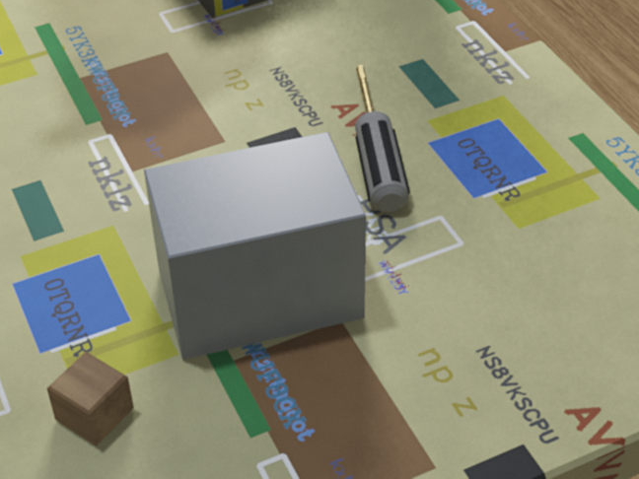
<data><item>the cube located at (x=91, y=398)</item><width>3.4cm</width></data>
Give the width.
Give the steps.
Physical size = 3.4 cm (as stated)
So the width is 3.4 cm.
